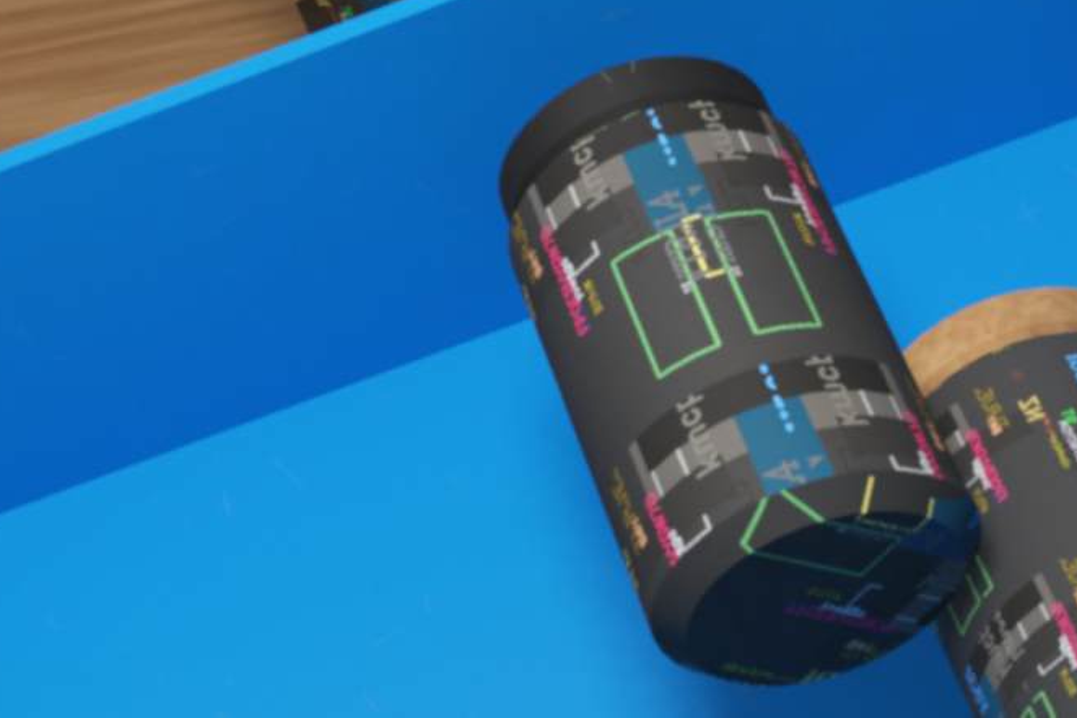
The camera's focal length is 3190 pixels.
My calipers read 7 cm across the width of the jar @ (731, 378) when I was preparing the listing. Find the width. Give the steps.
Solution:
True span ≈ 7.0 cm (as stated)
There's nothing to calculate: the width is 7.0 cm.
